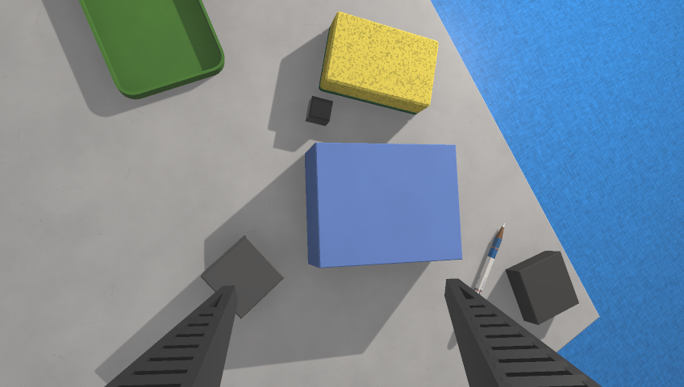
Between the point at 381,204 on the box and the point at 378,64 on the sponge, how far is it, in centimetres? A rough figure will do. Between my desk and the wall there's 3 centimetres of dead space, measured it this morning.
roughly 14 centimetres
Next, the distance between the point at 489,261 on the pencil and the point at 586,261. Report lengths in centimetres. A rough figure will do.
roughly 134 centimetres
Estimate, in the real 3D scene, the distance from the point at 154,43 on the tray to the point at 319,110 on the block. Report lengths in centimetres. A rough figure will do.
roughly 17 centimetres
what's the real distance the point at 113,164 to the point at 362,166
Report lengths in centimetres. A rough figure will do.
roughly 23 centimetres
